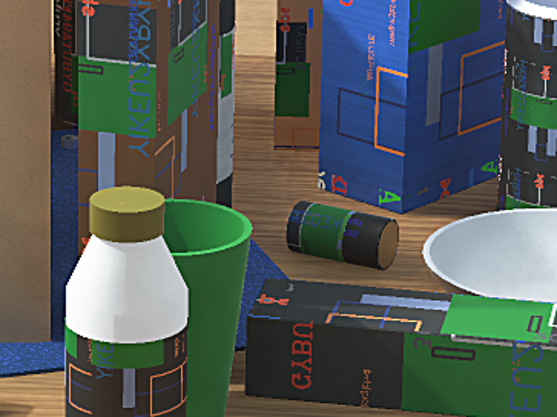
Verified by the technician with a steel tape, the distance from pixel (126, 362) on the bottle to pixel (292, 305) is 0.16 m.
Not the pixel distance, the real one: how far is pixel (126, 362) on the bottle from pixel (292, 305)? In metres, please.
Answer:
I'll go with the given 0.16 m.
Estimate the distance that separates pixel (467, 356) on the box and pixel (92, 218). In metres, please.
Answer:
I get 0.21 m.
